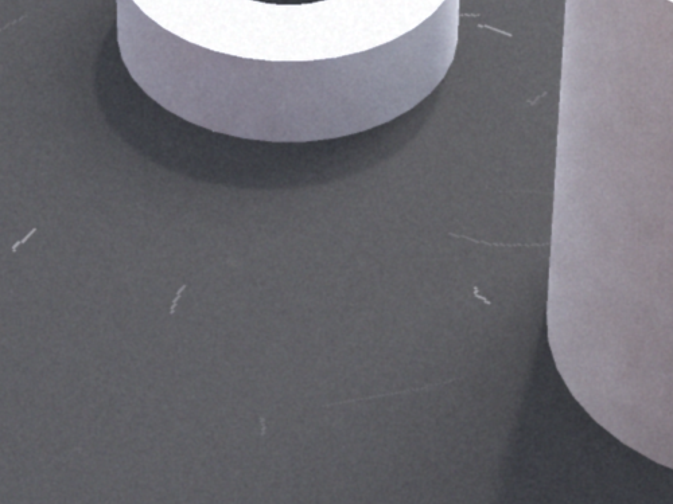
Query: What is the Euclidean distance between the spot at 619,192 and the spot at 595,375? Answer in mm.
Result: Close to 43 millimetres.
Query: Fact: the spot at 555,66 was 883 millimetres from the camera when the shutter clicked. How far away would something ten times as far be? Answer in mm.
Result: Going by the figure you gave, it's 8830 millimetres.
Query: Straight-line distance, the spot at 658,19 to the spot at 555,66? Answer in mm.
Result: I get 148 millimetres.
